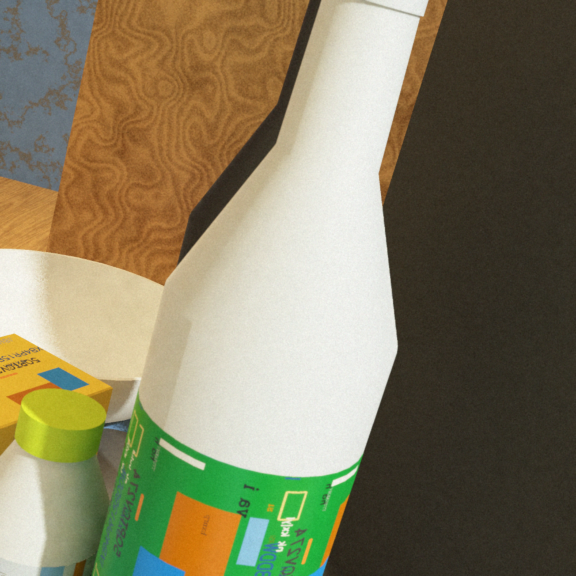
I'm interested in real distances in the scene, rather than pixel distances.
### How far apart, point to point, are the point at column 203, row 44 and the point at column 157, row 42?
4.3 centimetres

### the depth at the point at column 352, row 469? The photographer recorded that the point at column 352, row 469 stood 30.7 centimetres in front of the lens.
30.7 centimetres

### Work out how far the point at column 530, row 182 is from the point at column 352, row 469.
17.8 centimetres

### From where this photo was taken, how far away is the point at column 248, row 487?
28.6 centimetres

